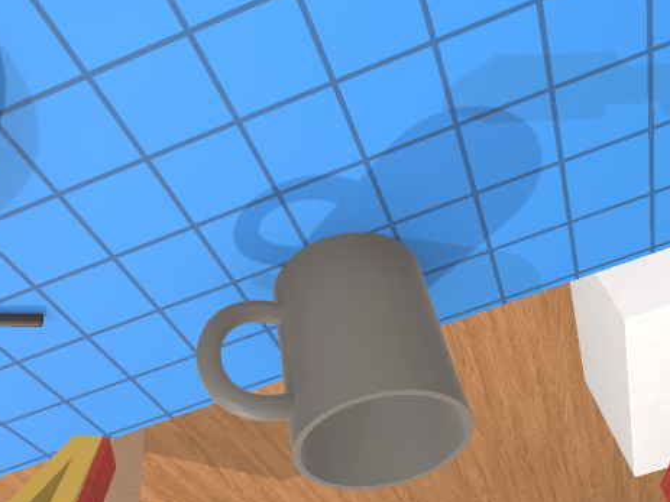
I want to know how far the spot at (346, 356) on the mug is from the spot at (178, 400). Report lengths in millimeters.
150
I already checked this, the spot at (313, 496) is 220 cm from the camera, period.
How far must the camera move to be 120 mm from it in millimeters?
2080
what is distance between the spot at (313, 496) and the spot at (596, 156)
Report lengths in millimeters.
2116
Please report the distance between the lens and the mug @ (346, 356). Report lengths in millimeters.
236
